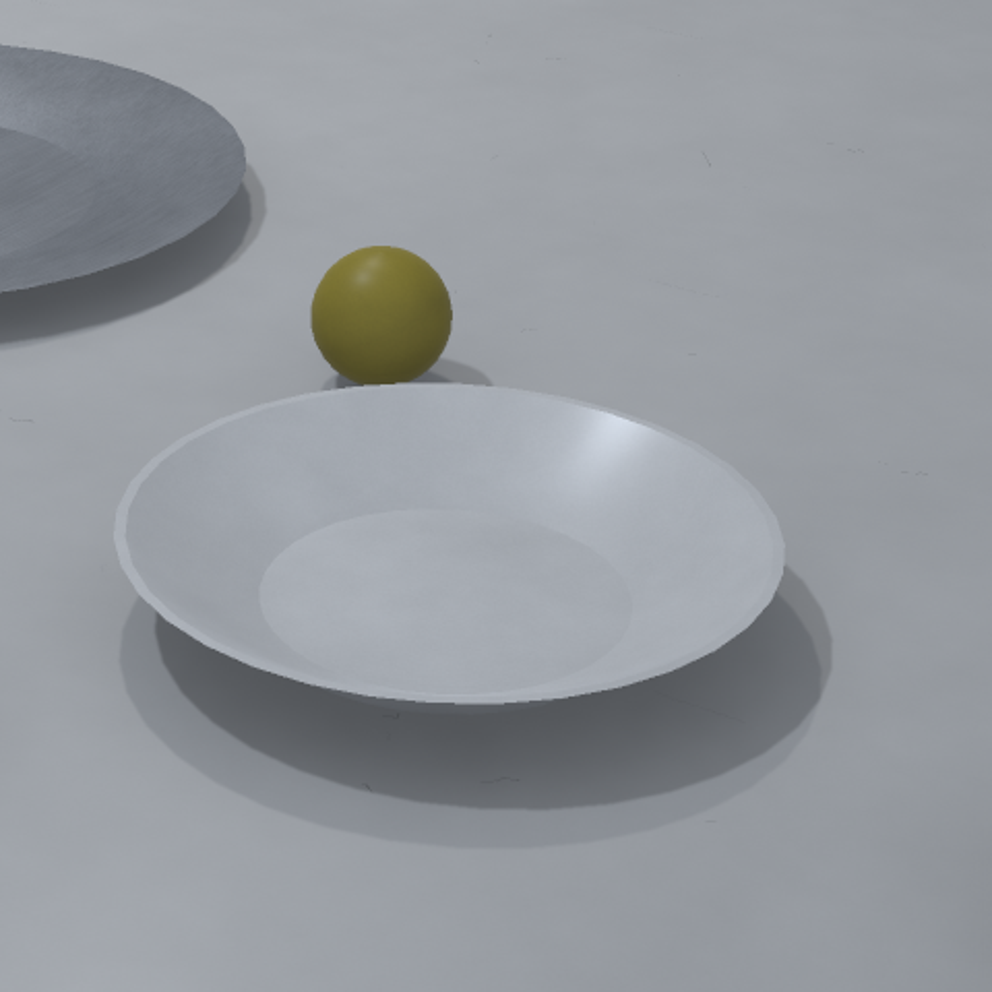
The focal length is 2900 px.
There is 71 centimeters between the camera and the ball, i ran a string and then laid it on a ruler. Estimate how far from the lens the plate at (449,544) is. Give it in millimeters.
The camera is 653 mm from the plate at (449,544).
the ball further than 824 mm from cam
no
